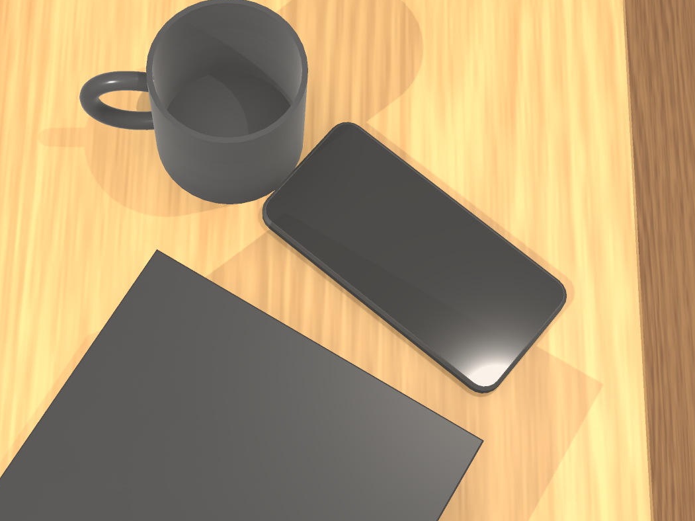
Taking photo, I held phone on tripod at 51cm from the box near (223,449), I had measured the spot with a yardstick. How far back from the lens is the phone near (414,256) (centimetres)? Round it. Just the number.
60

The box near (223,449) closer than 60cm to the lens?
yes

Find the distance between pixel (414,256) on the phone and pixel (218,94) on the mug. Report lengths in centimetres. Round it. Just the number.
11

